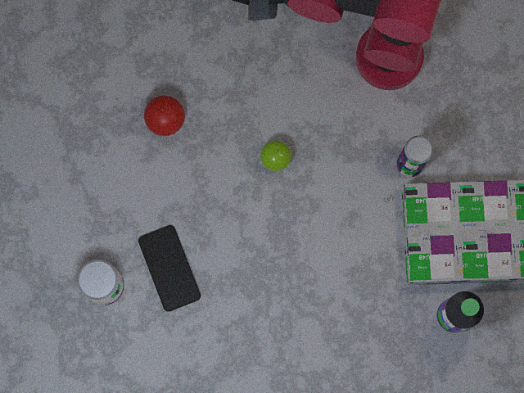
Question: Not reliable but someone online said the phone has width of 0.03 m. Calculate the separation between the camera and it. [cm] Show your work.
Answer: Physical size ≈ 7.4 cm
Endpoints: (150, 275), (187, 261)
Size in pixels = √((187 - 150)² + (275 - 261)²) = 40 px
Focal length ≈ 1200 px
Distance from the camera = focal length · physical size / size in pixels = 1200 · 7.4 / 40 = 222.0 cm
